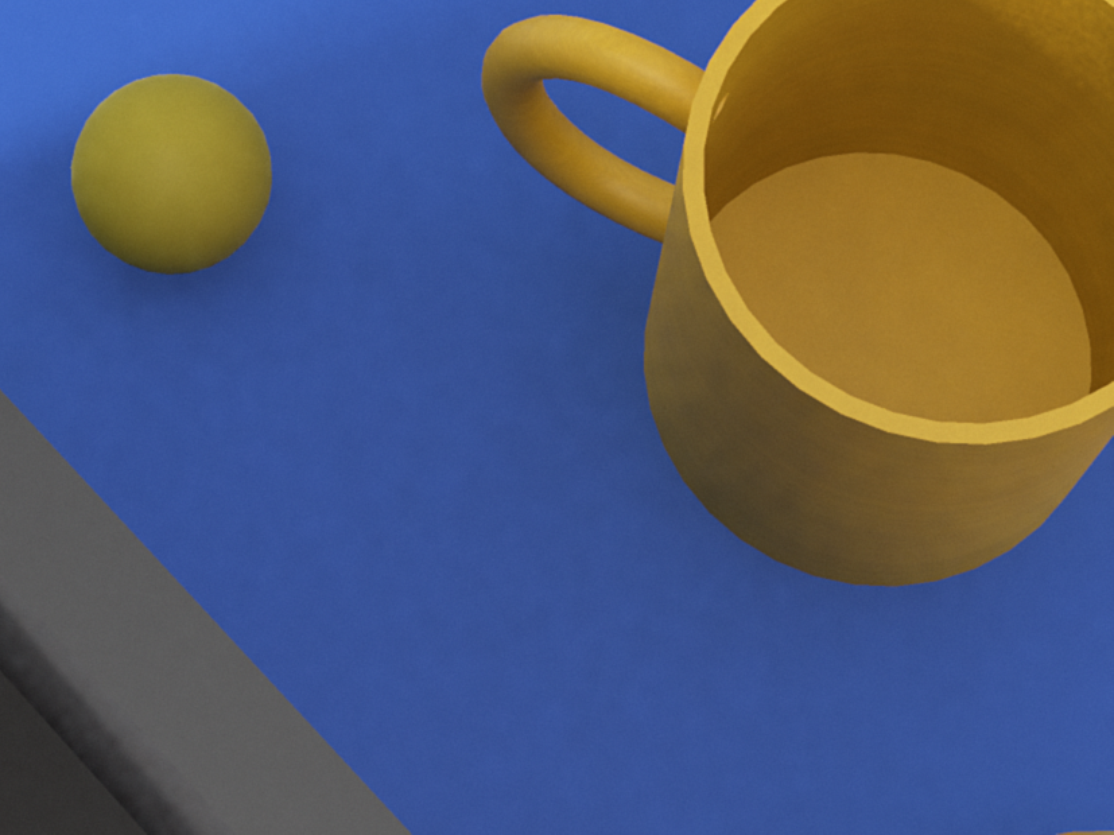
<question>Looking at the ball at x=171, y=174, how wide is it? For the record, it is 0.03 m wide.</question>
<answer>0.03 m</answer>
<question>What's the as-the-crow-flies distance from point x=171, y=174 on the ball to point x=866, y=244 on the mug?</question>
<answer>Approximately 0.11 m</answer>
